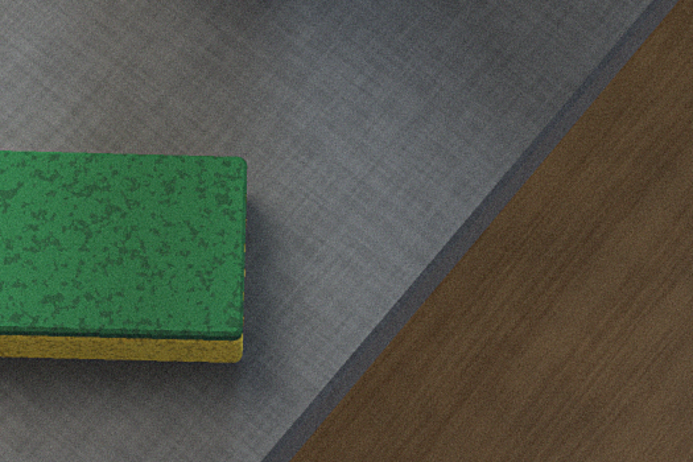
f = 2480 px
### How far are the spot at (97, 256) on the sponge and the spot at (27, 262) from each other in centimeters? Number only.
2

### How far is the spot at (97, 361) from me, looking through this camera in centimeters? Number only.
72.3

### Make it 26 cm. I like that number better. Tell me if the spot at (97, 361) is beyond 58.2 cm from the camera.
yes

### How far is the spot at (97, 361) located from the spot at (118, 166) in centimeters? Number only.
5.7

